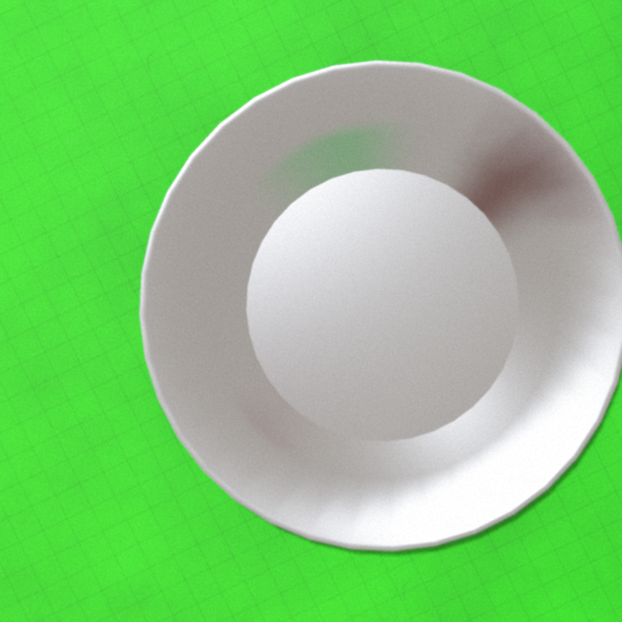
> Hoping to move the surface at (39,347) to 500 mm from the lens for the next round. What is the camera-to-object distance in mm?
657
